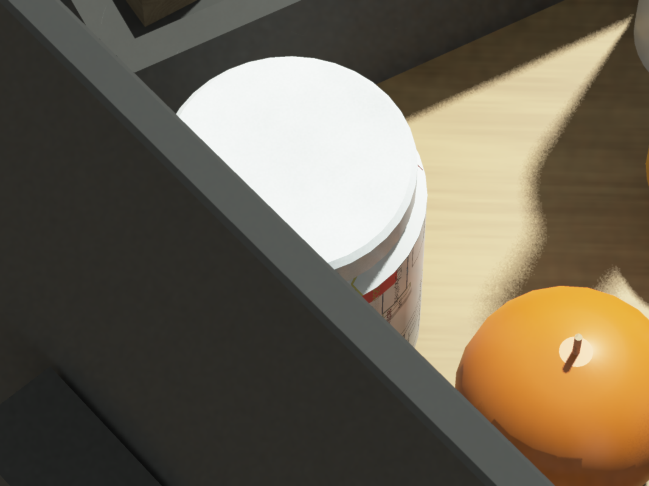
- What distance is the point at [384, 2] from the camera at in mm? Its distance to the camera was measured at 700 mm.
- 700 mm.
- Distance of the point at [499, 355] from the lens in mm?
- About 636 mm.
